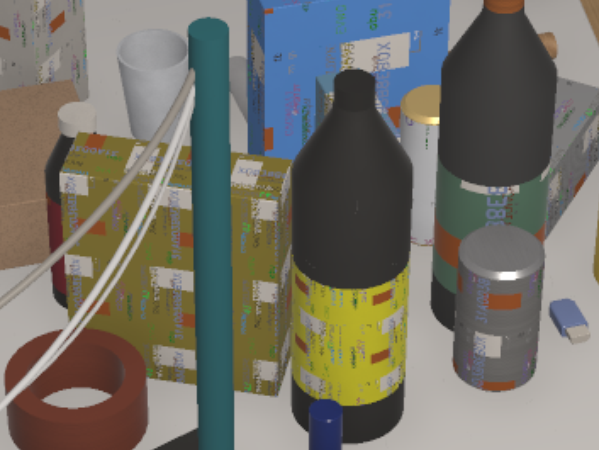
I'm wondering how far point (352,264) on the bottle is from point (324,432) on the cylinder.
0.15 m

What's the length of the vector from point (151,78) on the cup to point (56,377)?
0.33 m

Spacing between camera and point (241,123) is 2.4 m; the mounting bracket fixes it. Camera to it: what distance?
2.4 m

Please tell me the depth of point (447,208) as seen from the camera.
2.11 m

